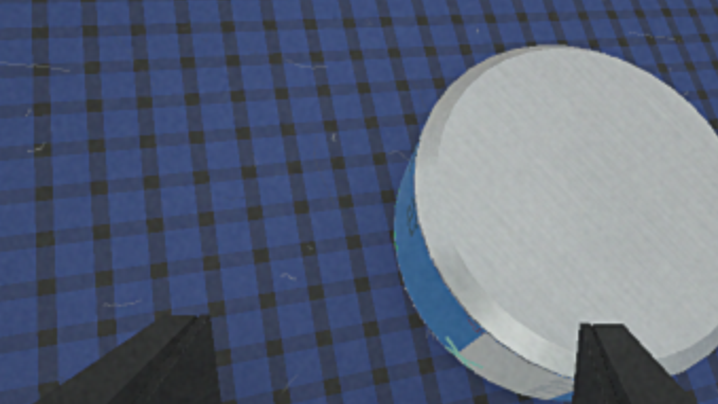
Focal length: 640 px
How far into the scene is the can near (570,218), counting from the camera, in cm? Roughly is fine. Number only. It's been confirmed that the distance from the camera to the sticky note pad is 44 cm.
13
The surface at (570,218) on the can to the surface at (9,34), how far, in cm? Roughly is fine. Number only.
15
